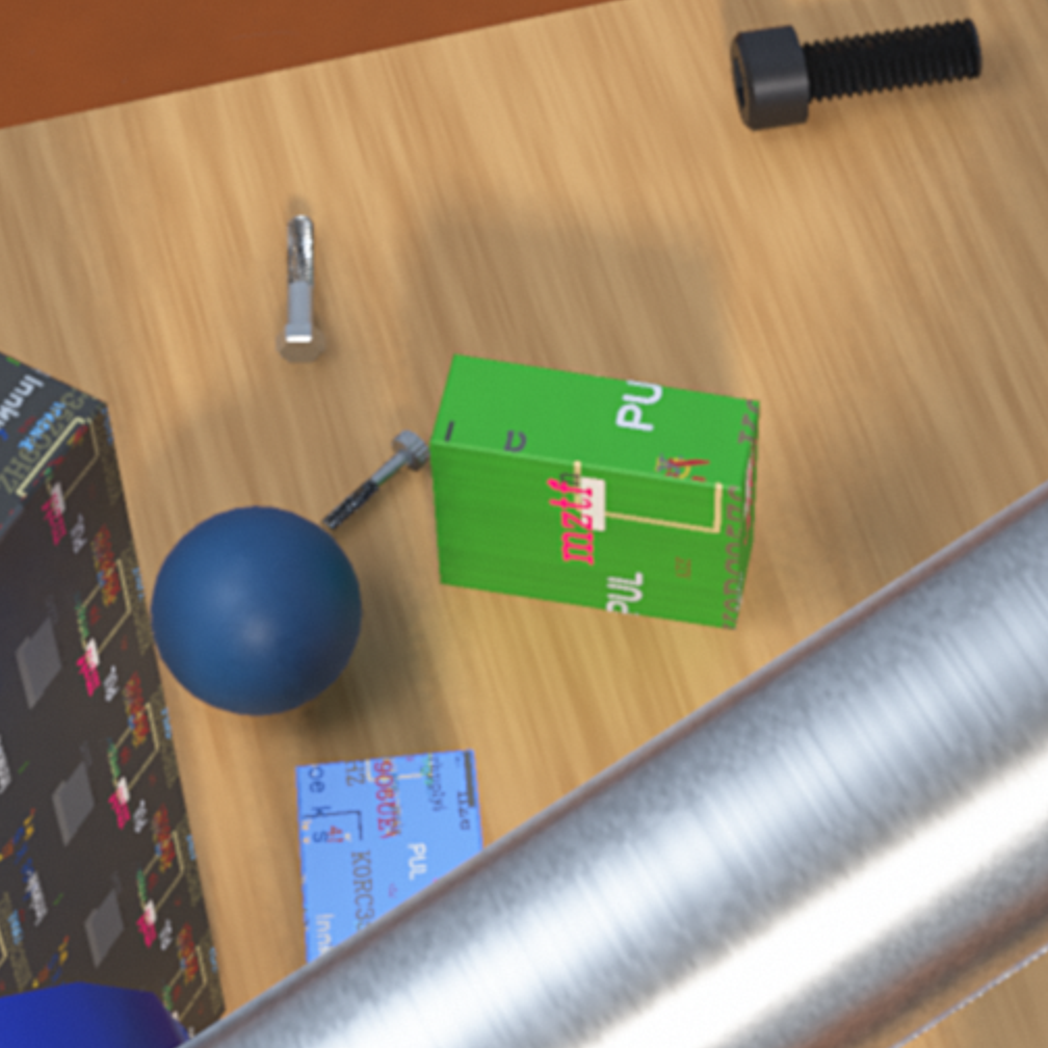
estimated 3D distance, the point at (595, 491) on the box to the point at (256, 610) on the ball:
9.5 cm.
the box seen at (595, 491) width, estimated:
8.8 cm.
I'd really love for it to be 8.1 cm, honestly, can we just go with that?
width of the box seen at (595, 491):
8.8 cm.
